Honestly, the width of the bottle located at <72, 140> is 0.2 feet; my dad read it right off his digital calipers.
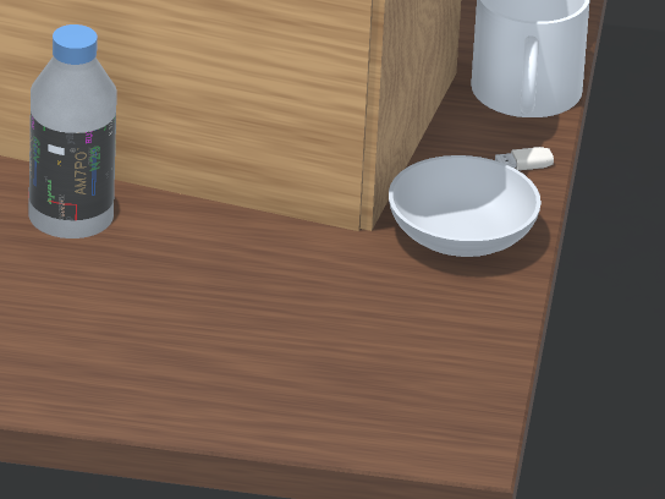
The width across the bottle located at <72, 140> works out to 0.2 feet.
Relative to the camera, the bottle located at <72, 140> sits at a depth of 12.9 feet.
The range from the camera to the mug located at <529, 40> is 13.4 feet.
